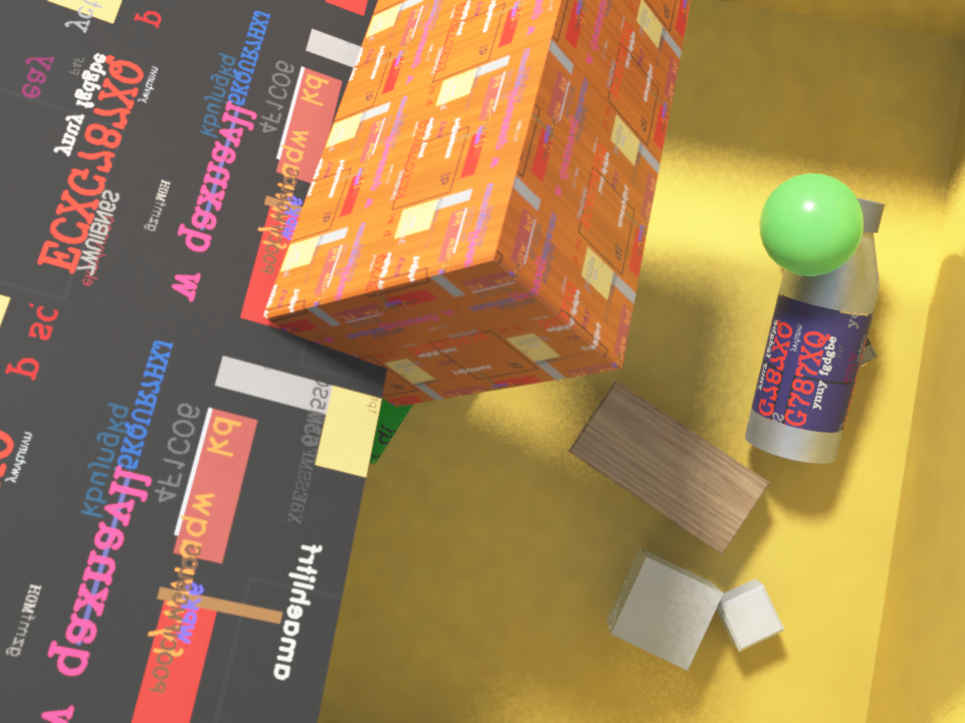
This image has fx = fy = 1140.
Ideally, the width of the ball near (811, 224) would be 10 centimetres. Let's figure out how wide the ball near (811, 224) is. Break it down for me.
Distance from the camera ≈ 47.7 cm
Edge pixels: (759, 224), (862, 224)
Size in the image = 862 - 759 = 103 px
Physical size = distance from the camera · size in the image / focal length = 47.7 · 103 / 1140 = 4.3 cm
